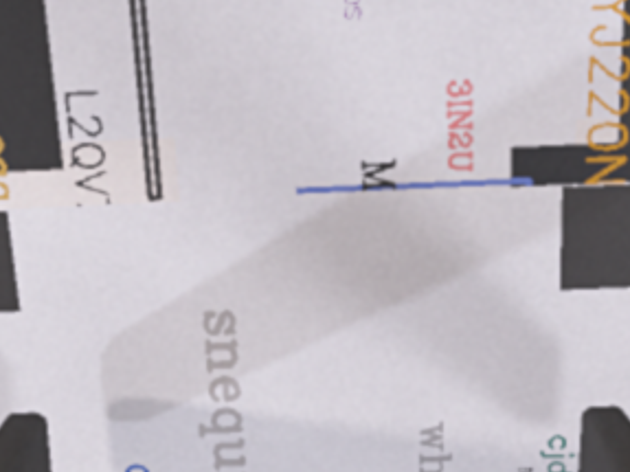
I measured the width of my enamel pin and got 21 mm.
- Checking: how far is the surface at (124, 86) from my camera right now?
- 143 mm
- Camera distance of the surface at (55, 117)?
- 144 mm
